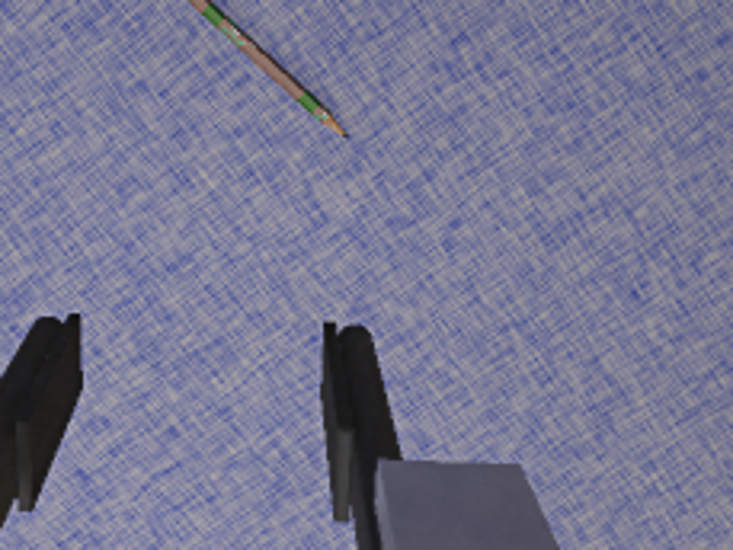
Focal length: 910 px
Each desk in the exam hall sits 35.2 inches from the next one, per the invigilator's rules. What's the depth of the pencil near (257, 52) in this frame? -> 16.6 inches or so.
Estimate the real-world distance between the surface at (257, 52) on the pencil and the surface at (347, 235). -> Looks like 4.1 inches.
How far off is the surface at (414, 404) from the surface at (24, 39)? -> 10.8 inches
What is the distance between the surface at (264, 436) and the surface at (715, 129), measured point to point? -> It's about 10.9 inches.
